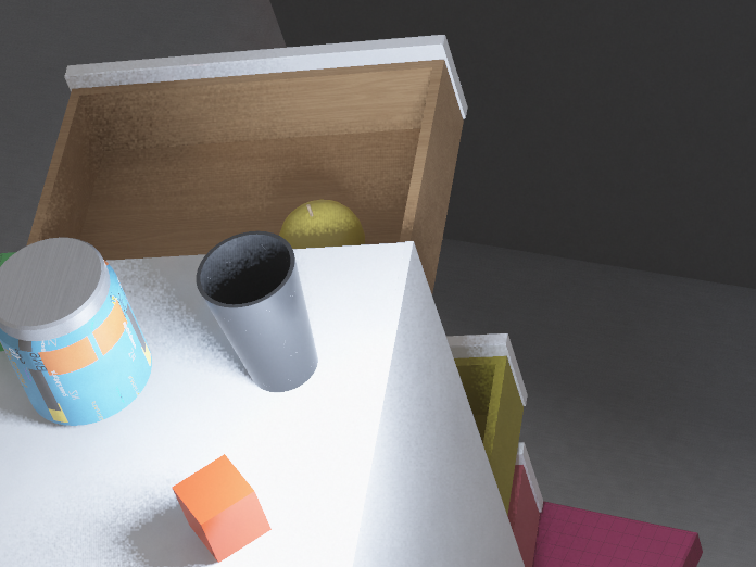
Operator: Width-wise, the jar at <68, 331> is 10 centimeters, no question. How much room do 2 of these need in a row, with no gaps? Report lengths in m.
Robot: That would be 0.2 metres.
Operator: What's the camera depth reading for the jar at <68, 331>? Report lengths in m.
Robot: That's 2.31 metres.
